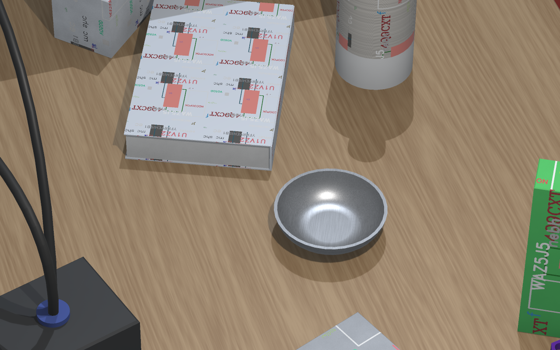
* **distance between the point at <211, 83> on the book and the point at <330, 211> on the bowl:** 0.18 m.
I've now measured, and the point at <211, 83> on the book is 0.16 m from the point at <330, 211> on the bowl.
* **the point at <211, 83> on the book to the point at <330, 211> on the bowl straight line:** 0.16 m.
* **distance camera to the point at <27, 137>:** 2 m.
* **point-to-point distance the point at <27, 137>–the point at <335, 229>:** 0.28 m.
